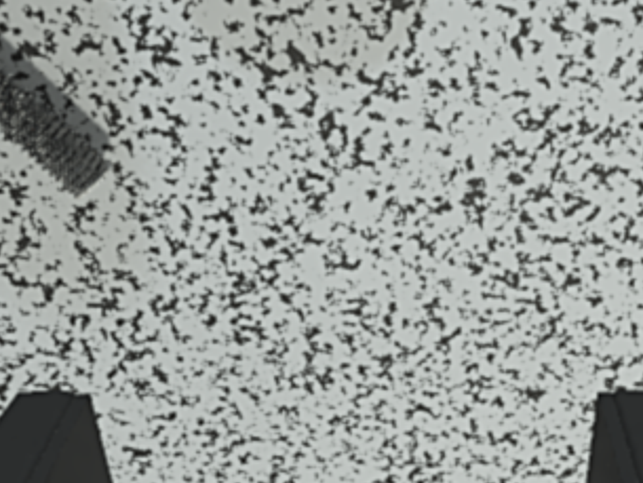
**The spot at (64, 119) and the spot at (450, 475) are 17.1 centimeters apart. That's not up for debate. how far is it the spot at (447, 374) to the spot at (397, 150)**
About 8.1 centimeters

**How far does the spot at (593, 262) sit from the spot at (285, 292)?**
About 9.1 centimeters

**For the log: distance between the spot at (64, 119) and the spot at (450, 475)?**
17.1 centimeters

